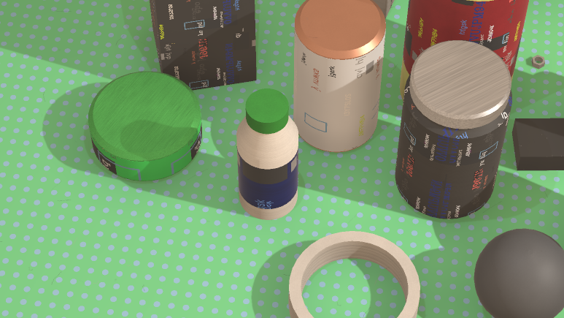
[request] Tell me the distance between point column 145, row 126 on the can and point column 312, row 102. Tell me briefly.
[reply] Just about 12.8 centimetres.
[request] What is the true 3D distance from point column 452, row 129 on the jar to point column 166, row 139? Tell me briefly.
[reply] approx 22.3 centimetres
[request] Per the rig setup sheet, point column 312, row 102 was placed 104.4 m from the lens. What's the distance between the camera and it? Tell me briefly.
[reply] That 104.4 m doesn't fit this picture. I'd estimate 104.4 centimetres.
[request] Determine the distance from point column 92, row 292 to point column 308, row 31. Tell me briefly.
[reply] Around 24.3 centimetres, point to point.
